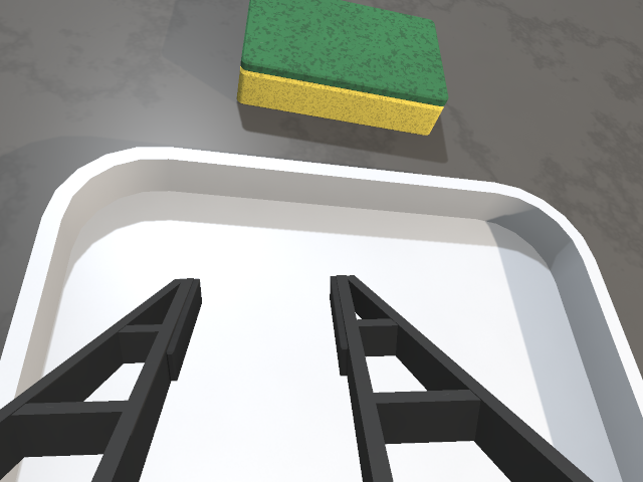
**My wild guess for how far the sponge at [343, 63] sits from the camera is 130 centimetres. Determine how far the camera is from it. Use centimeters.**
It's 28.3 centimetres away.

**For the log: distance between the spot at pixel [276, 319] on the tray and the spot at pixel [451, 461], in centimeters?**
Roughly 8.9 centimetres in a straight line.

